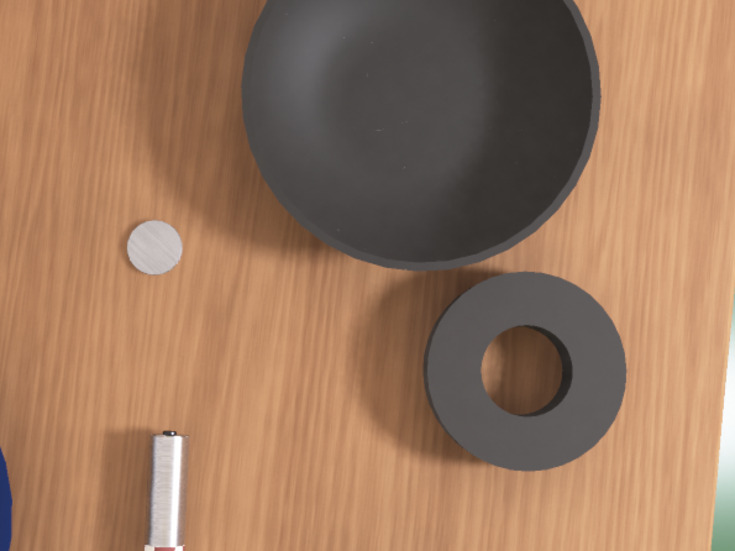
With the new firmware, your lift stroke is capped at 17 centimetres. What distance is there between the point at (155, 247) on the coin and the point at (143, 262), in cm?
about 0.7 centimetres

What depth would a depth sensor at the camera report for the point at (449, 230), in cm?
about 45.6 centimetres

